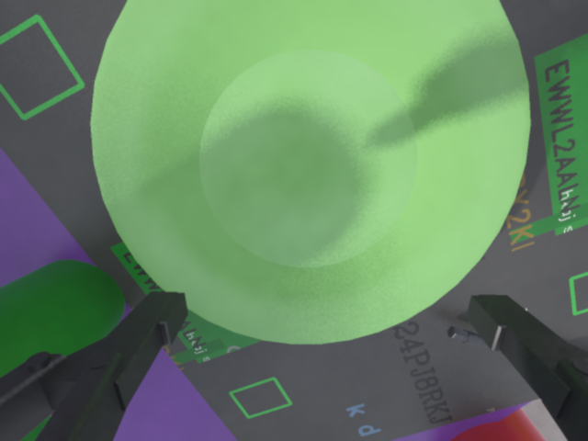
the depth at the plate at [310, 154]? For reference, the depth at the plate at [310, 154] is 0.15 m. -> 0.15 m from the camera.
